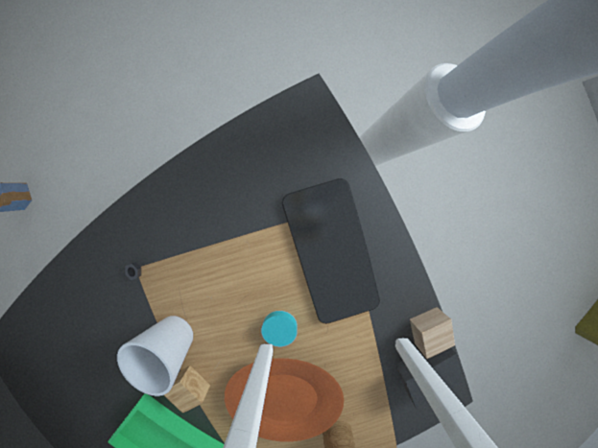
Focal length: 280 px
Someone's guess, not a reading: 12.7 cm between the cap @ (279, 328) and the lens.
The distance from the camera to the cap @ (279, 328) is 30.1 cm.
